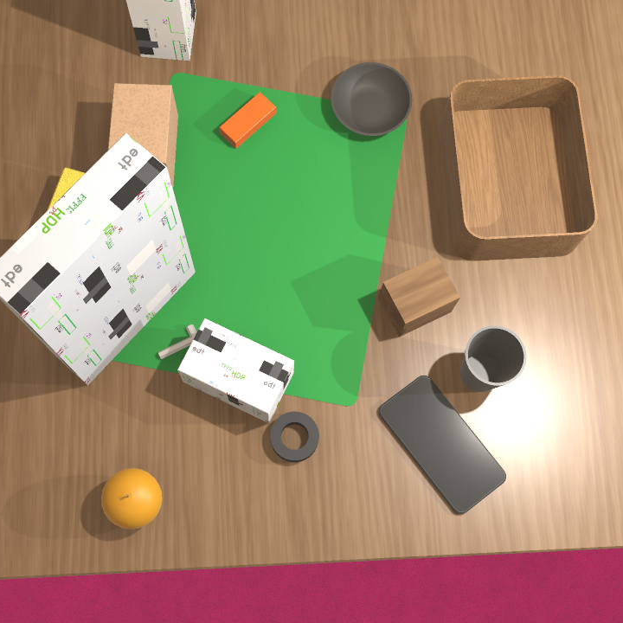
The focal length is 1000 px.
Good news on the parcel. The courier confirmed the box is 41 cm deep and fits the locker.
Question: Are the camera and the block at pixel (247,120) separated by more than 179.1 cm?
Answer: no

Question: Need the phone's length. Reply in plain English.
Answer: It measures roughly 15.5 cm.

